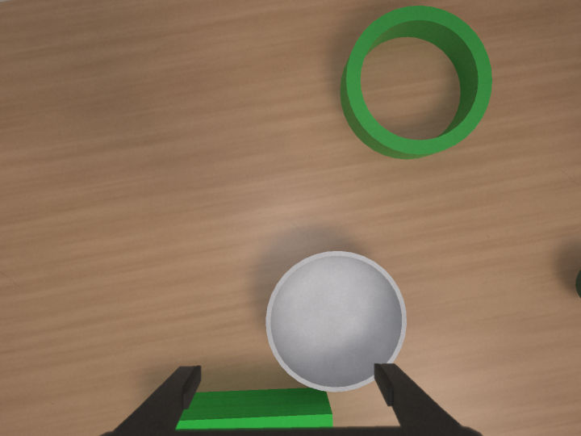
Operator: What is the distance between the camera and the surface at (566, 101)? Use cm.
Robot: That's 27.5 cm.
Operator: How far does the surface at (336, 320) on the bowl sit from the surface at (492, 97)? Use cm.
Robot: I'd say 19.2 cm.
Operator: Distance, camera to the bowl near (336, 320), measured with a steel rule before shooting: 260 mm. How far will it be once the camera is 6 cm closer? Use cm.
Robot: Going by the figure you gave, it's 20 cm.
